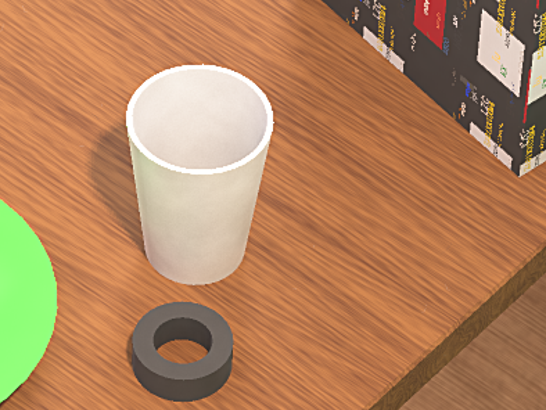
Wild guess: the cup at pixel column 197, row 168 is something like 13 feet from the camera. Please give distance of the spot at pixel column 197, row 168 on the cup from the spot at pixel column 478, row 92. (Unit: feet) 0.5 feet
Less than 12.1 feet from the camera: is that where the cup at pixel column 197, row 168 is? Yes
